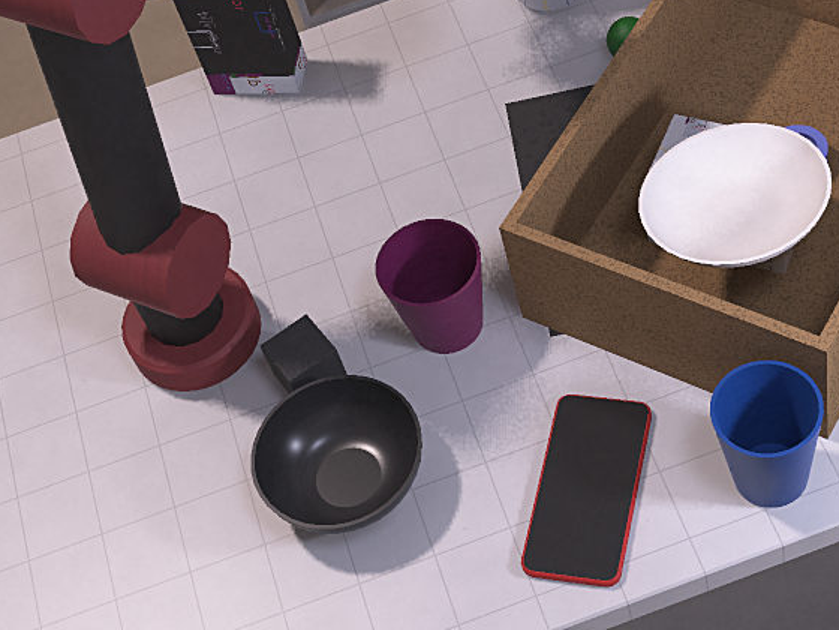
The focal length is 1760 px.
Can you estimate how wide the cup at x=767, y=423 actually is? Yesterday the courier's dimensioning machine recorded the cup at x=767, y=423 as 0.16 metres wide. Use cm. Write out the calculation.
True size = 16.0 cm, as given
Answer: 16.0 cm
